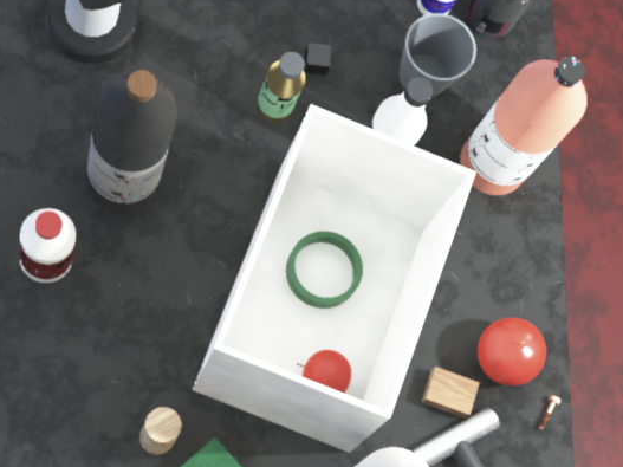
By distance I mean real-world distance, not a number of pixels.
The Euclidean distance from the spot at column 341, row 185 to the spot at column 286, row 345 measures 0.21 m.
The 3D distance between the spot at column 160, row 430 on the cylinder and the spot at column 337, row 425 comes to 0.2 m.
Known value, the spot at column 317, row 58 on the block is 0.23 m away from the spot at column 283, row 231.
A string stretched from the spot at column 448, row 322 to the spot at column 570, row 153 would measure 1.04 m.
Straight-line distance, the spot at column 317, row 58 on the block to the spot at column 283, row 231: 0.23 m.
